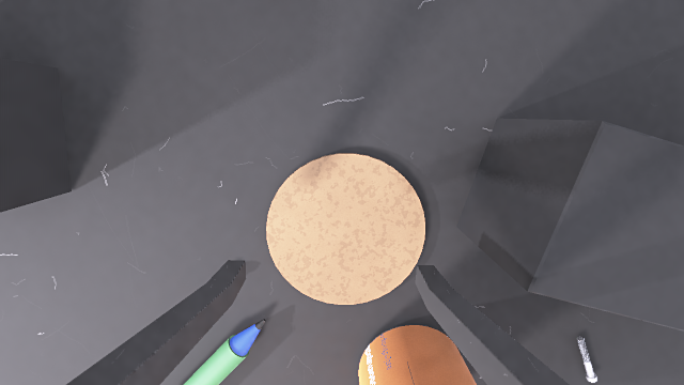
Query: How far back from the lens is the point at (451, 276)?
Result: 20.5 cm
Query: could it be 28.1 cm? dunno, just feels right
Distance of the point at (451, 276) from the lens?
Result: 20.5 cm
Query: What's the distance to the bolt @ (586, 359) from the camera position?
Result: 21.6 cm
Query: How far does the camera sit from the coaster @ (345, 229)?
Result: 19.2 cm
